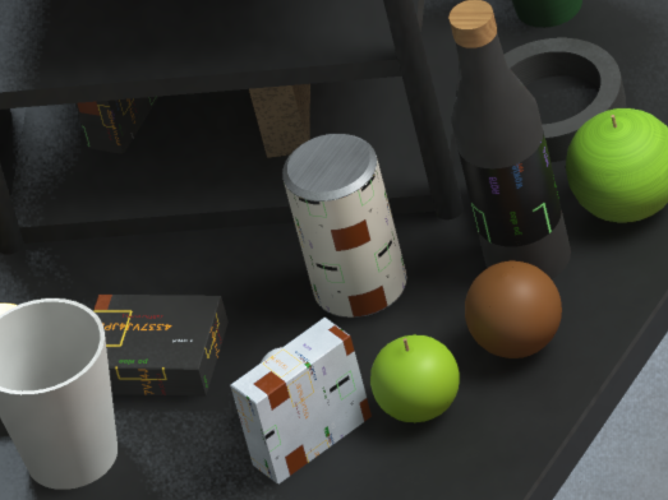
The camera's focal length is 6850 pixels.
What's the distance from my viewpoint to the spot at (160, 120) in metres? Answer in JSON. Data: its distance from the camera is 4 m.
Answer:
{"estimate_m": 4}
